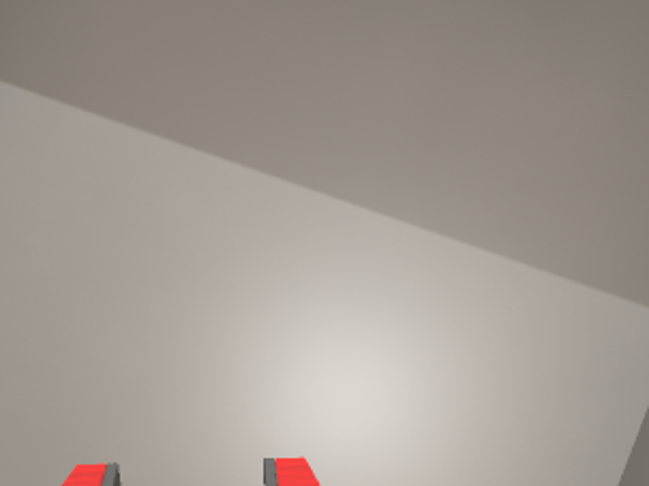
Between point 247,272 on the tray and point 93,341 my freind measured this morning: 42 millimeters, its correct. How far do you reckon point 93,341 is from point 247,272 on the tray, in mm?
42mm
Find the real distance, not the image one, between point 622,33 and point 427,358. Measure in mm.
86mm
